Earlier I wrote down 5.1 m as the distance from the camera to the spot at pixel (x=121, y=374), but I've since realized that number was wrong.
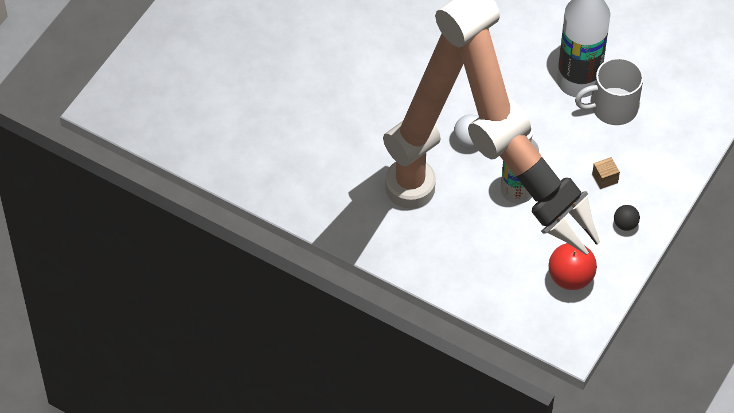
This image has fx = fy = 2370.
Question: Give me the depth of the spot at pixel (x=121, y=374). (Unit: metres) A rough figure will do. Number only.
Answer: 4.3

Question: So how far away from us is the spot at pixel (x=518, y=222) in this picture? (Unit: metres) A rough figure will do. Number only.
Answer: 3.9

